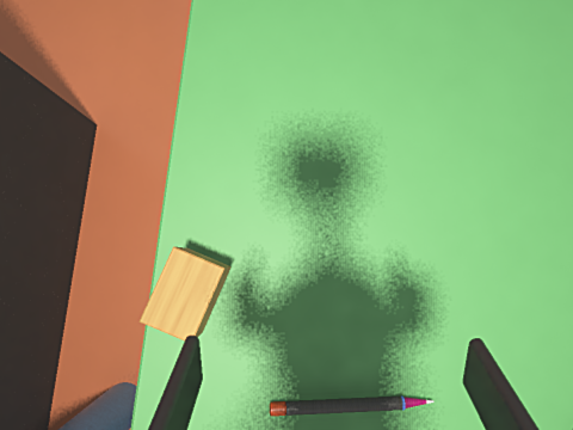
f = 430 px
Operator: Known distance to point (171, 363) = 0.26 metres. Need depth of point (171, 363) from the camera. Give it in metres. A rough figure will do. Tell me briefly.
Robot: Point (171, 363) has a depth from the camera of 0.26 metres.
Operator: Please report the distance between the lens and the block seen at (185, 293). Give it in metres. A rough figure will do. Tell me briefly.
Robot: The range from the camera to the block seen at (185, 293) is 0.23 metres.
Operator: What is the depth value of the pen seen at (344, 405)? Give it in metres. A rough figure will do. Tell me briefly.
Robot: The camera is separated from the pen seen at (344, 405) by 0.25 metres.
